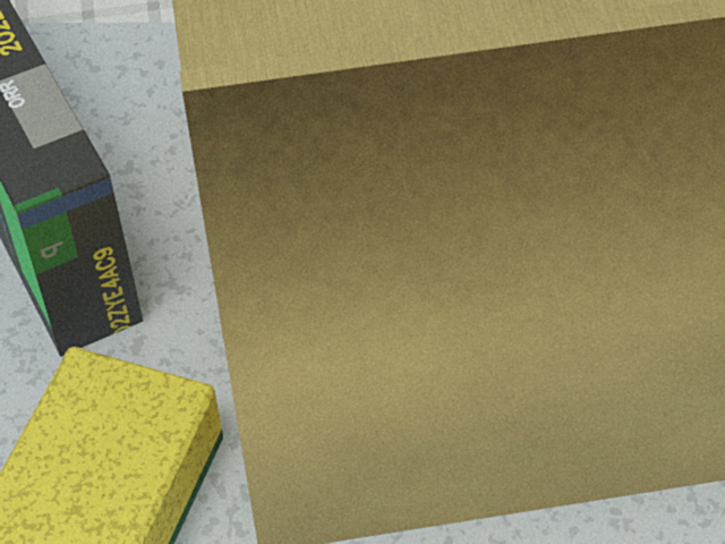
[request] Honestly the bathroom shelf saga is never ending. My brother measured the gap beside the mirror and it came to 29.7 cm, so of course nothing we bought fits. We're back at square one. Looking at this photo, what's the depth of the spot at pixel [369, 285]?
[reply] That's 50.3 cm.
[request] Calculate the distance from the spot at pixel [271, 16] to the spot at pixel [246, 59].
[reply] Approximately 1.7 cm.
